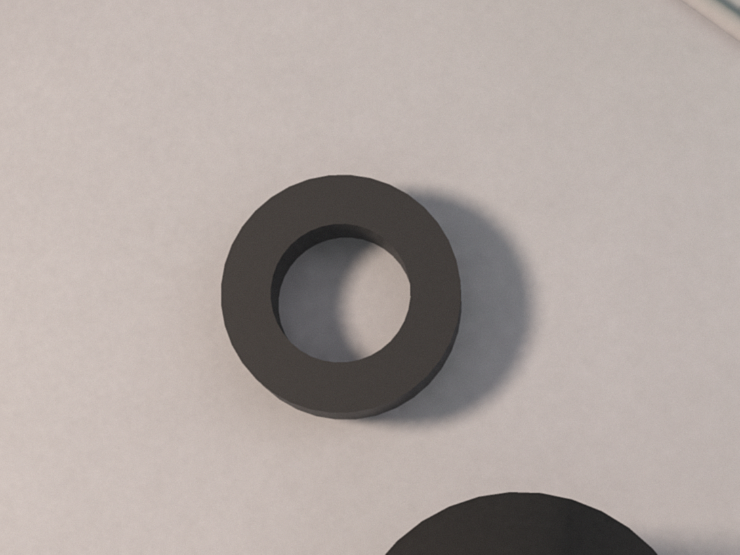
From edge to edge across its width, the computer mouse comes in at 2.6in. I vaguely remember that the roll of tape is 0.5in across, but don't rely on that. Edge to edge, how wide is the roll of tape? 2.2in
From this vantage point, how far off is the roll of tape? 19in
